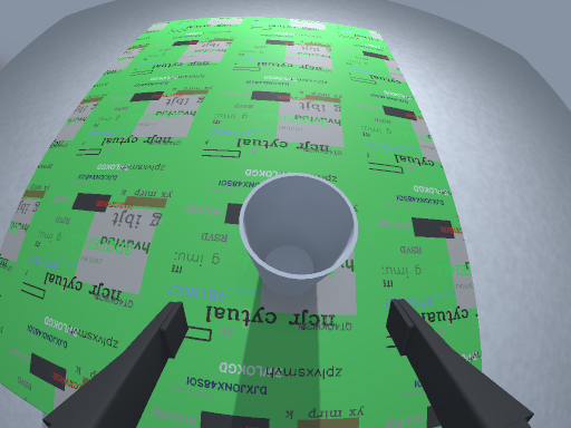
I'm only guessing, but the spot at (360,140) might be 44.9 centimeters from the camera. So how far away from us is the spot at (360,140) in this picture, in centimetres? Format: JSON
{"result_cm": 40}

